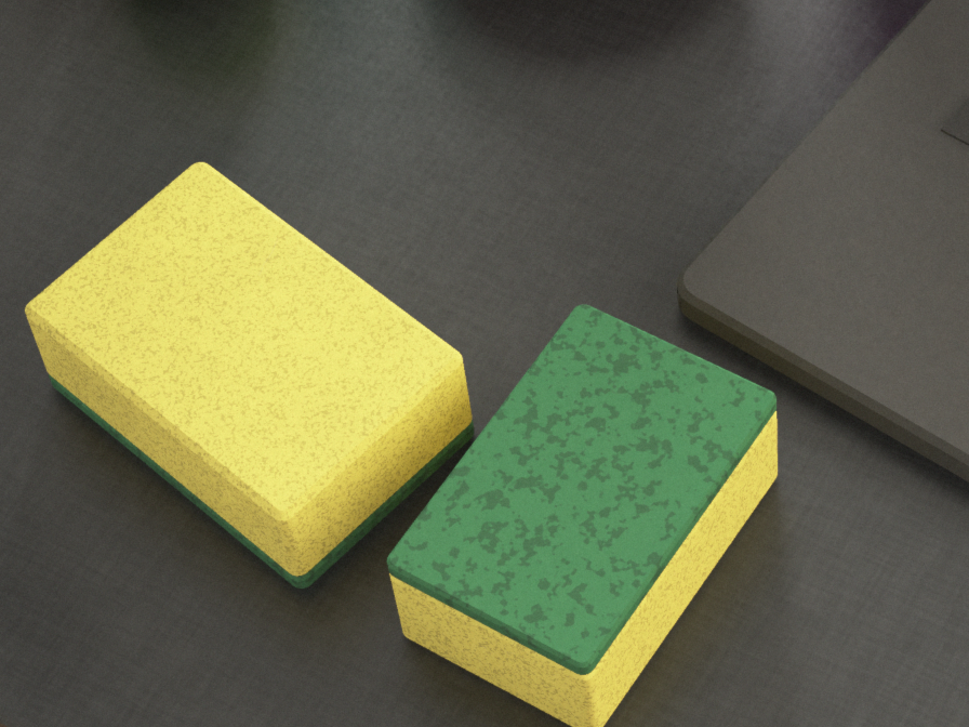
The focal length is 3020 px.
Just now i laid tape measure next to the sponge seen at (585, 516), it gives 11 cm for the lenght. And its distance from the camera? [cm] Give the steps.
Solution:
Physical size: about 11.0 cm (from the question)
Edges: (474, 672), (694, 355)
Size in the image = sqrt((694 - 474)^2 + (672 - 355)^2) = 386 px
Depth = focal length * physical size / size in the image = 3020 * 11.0 / 386 = 86.1 cm
